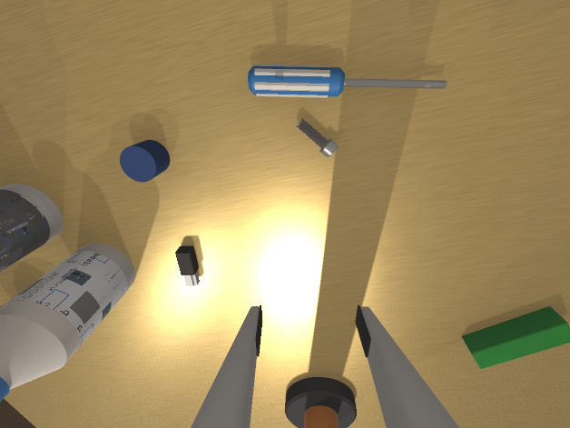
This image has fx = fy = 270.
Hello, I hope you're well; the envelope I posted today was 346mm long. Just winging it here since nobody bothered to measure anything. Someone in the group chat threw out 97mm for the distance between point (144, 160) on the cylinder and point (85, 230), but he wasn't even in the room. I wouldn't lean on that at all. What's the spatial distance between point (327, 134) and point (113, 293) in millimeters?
235
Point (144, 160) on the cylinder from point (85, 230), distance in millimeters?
120
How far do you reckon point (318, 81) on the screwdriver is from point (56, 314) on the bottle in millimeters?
248
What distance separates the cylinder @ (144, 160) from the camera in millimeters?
201
